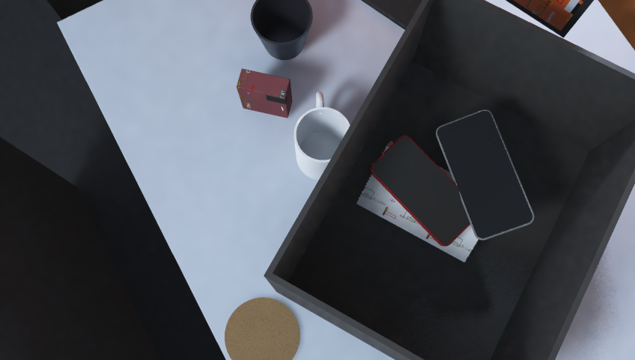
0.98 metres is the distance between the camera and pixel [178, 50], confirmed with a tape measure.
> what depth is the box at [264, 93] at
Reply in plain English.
The camera is 0.875 metres from the box at [264, 93].
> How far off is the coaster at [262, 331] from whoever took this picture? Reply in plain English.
It's 0.876 metres away.
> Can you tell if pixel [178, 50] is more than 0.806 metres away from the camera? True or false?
True
